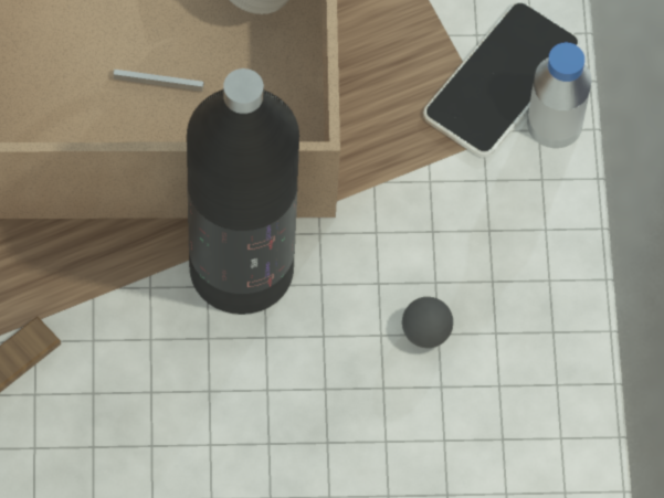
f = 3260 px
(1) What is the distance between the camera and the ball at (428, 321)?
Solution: The camera sees the ball at (428, 321) at a depth of 2.67 m.
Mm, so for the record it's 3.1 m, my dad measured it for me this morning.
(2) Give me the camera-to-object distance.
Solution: The camera is separated from the ball at (428, 321) by 3.1 m.
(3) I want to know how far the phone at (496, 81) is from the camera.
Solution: The depth at the phone at (496, 81) is 3.26 m.
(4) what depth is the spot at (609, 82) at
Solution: Seen from the camera, the spot at (609, 82) lies at a depth of 4.14 m.
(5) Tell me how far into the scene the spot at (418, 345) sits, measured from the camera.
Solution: The depth at the spot at (418, 345) is 3.12 m.
